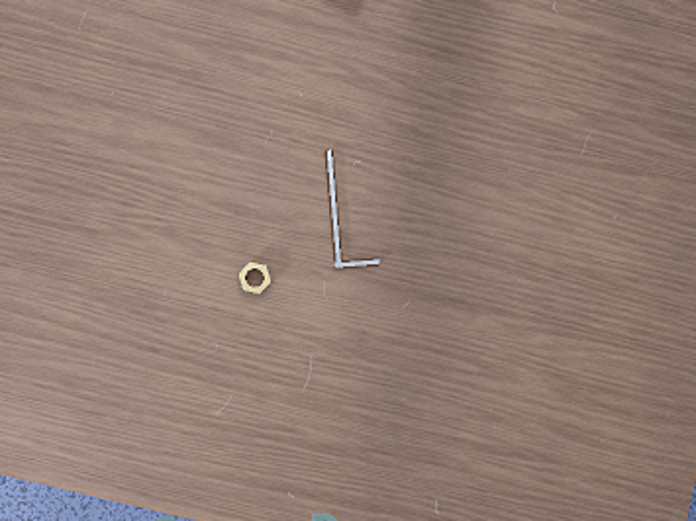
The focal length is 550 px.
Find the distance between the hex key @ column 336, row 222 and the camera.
37.7 cm

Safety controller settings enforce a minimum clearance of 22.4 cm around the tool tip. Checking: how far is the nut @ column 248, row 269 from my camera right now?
36.1 cm

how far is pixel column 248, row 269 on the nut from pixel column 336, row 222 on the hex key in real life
6.8 cm

